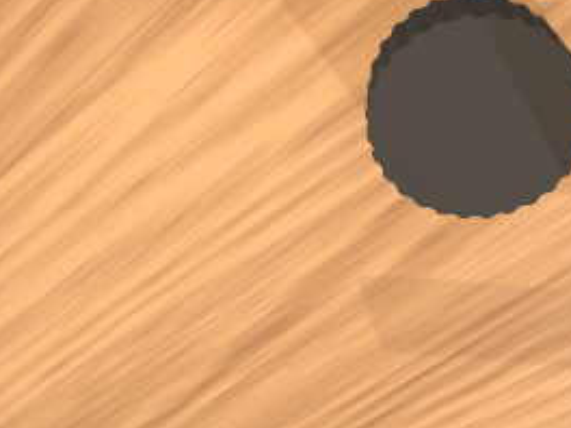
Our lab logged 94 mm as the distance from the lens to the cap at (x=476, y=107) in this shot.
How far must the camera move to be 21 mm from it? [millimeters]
It works out to 73 mm.

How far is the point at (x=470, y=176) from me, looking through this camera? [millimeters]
The point at (x=470, y=176) is at a depth of 100 mm.

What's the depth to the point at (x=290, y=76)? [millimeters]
The point at (x=290, y=76) sits 109 mm from the camera.

